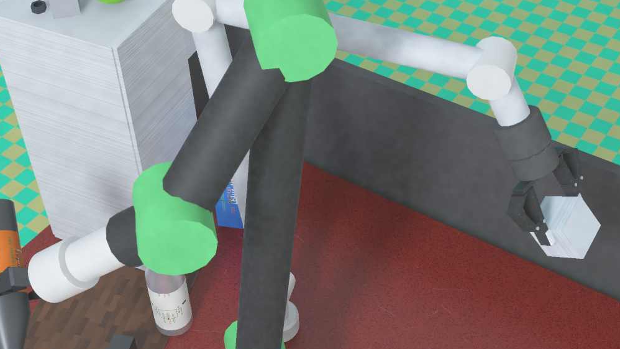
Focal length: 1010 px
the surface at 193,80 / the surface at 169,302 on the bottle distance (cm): 56.6
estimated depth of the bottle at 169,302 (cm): 154.7
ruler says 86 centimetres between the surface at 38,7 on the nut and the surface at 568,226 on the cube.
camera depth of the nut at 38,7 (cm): 155.5
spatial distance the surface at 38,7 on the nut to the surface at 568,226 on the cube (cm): 86
